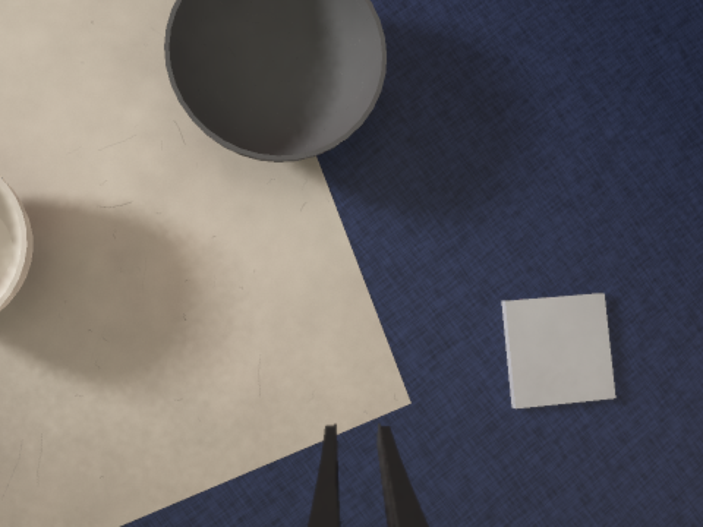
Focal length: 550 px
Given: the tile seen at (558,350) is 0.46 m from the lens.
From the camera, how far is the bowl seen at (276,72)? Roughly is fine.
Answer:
0.44 m.
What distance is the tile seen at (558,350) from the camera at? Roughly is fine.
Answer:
0.46 m from the camera.
